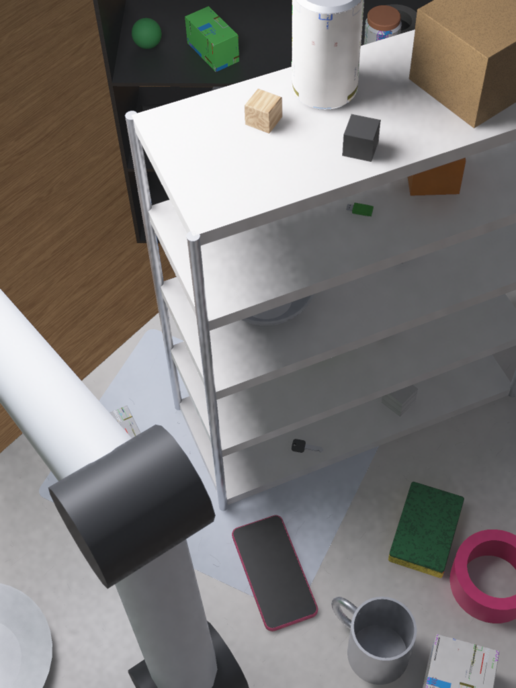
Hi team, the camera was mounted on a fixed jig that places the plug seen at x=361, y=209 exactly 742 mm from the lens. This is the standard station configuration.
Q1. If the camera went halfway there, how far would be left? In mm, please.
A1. 371 mm

